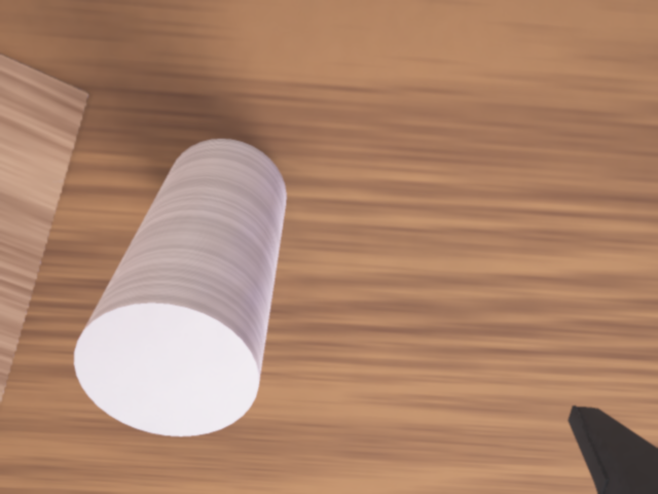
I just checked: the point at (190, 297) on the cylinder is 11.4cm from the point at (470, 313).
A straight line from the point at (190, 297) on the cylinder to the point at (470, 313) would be 11.4cm long.
